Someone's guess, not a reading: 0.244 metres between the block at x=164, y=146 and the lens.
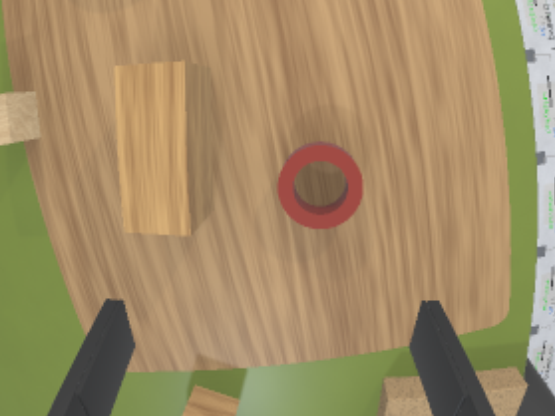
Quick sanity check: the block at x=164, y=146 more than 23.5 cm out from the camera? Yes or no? No.
